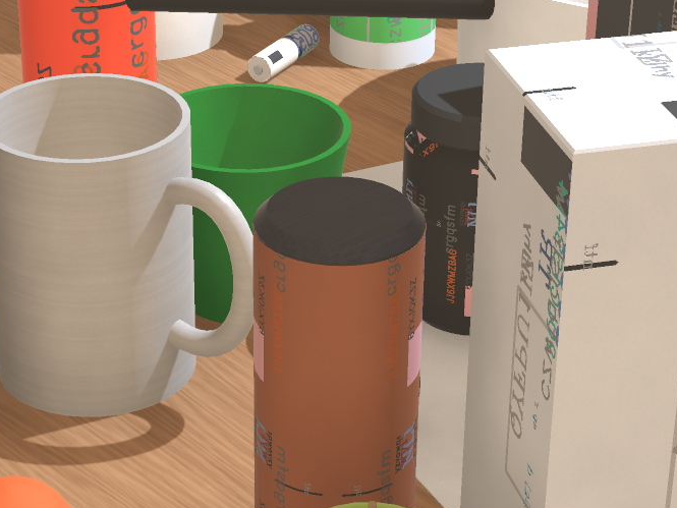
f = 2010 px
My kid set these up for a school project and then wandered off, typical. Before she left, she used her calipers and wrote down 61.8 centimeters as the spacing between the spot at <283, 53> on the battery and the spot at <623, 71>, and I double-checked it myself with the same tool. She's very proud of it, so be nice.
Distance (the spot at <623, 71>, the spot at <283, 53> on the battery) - 61.8 centimeters
